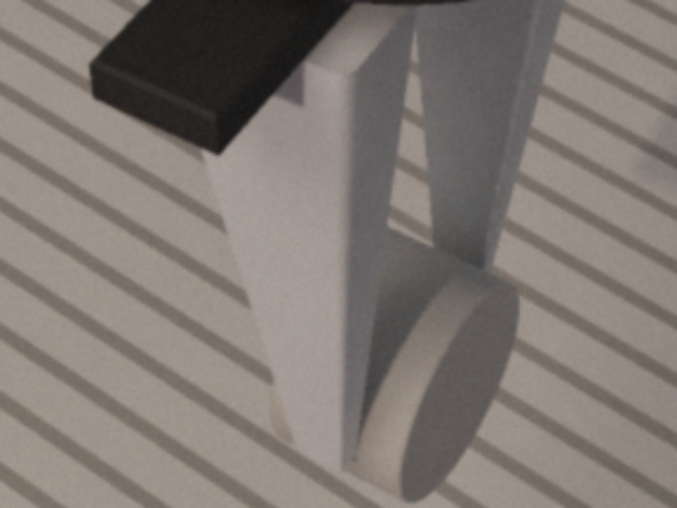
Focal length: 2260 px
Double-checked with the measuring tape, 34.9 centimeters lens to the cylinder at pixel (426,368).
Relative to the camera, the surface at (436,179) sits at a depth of 36.5 centimeters.
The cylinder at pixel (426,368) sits 34.9 centimeters from the camera.
